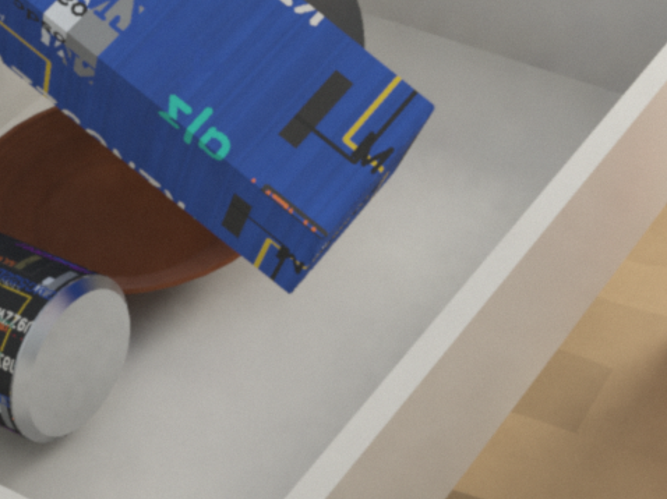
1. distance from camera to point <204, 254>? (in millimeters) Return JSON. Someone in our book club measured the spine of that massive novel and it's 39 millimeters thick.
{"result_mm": 733}
